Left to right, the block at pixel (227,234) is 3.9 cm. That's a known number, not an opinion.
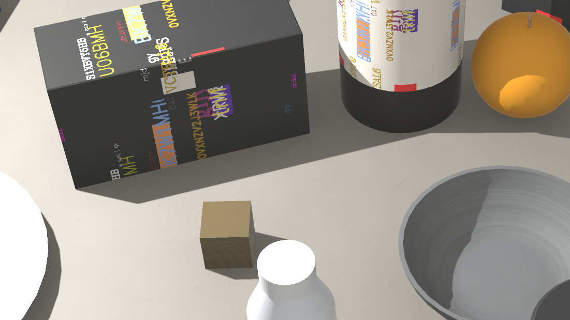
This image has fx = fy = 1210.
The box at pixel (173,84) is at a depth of 88.4 cm.
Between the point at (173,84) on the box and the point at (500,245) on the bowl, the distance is 26.6 cm.
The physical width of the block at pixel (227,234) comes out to 3.9 cm.
